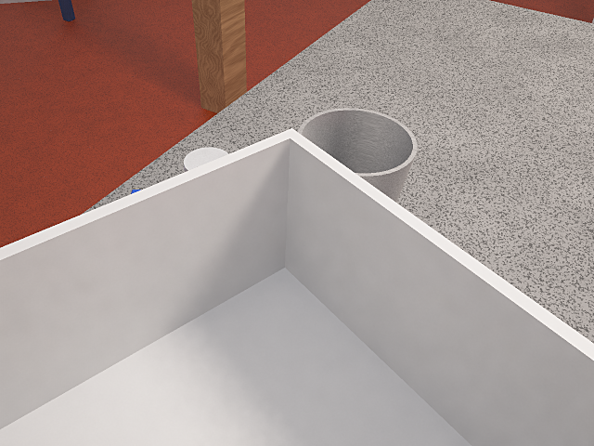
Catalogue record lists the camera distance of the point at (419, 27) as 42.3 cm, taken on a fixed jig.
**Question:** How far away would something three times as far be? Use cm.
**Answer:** 126.9 cm

